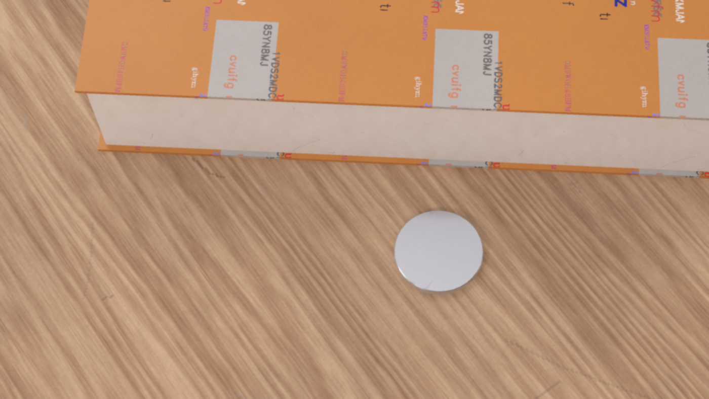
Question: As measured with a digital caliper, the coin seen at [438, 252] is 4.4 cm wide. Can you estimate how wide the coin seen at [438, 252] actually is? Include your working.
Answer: True span = 4.4 cm, as given
Answer: 4.4 cm
